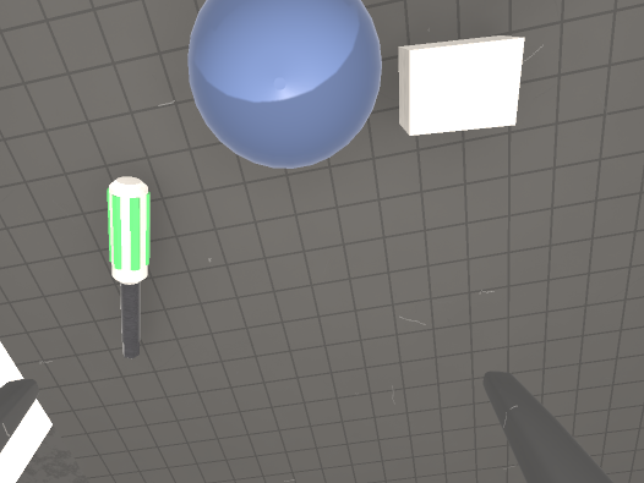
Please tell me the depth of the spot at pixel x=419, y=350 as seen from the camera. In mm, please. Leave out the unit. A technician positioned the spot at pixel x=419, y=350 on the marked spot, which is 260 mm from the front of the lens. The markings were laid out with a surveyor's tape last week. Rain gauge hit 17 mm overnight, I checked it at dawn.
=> 260
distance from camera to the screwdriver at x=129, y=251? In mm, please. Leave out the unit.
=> 211
